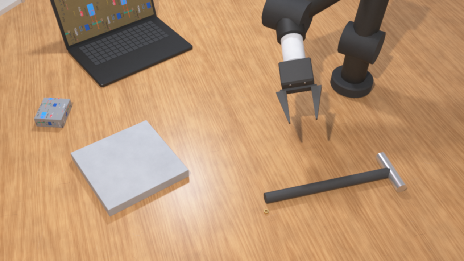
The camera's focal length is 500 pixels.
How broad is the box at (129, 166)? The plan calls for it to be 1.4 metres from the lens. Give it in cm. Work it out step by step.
Depth ≈ 122.4 cm
Endpoints: (89, 185), (167, 145)
Size in the image = √((167 − 89)² + (185 − 145)²) = 88 px
Real size = depth × size in the image / focal length = 122.4 × 88 / 500 = 21.5 cm
